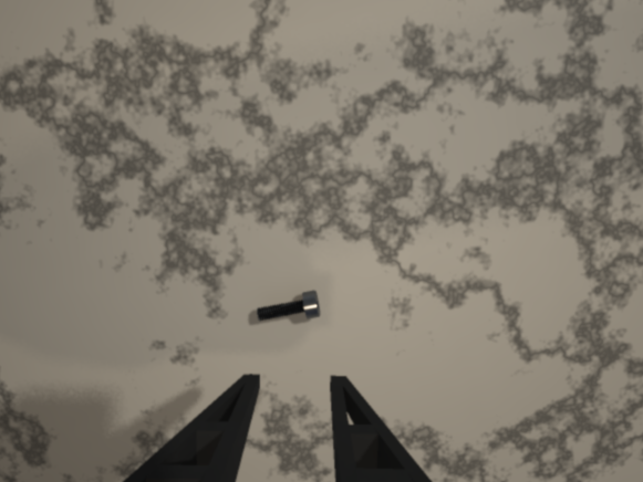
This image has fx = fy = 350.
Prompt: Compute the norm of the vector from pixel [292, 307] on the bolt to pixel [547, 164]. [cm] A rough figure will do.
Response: 12 cm or so.

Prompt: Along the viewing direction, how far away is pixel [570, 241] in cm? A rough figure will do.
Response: 15 cm, roughly.

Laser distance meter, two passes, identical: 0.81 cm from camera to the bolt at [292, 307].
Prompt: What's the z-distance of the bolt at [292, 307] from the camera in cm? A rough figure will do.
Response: Roughly 15 cm. The 0.81 cm figure must have the wrong number or unit.

